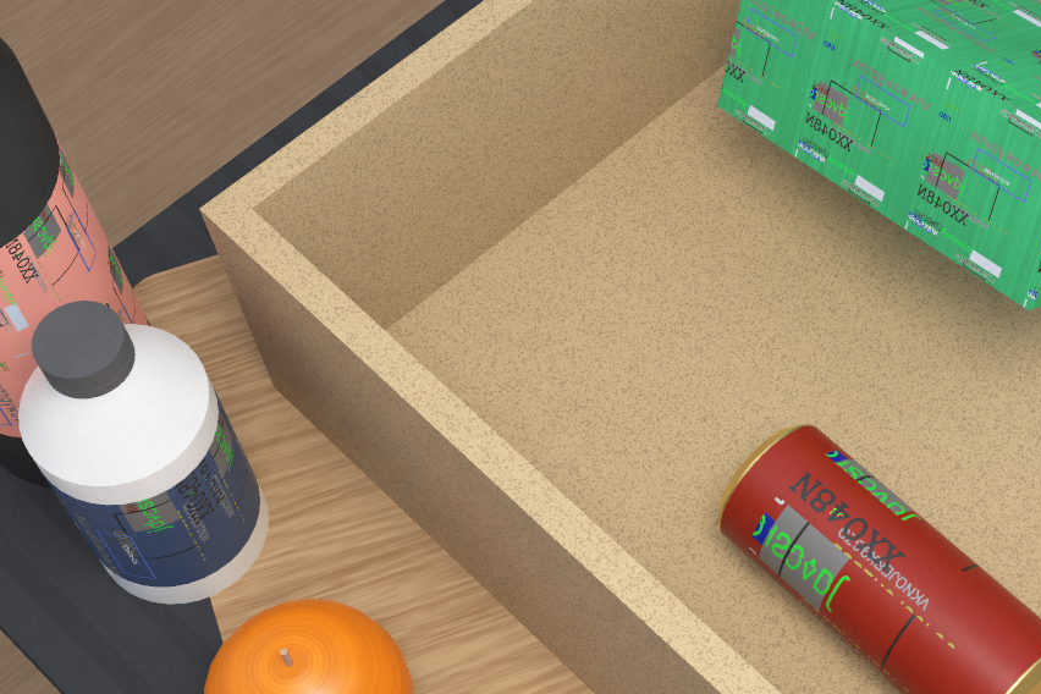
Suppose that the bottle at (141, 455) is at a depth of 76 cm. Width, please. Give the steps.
Depth: about 76.0 cm (as stated)
Endpoints: (60, 500), (218, 399)
Size in pixels = sqrt((218 - 60)^2 + (500 - 399)^2) = 188 px
Focal length: about 2060 px
Actual size = depth * size in pixels / focal length = 76.0 * 188 / 2060 = 6.9 cm
